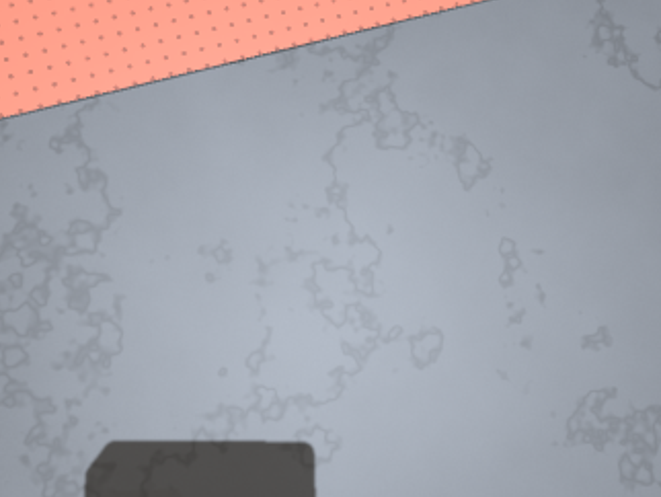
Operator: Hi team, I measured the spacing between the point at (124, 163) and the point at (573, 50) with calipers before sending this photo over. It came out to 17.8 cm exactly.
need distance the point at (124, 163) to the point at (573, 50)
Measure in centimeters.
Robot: 17.8 cm
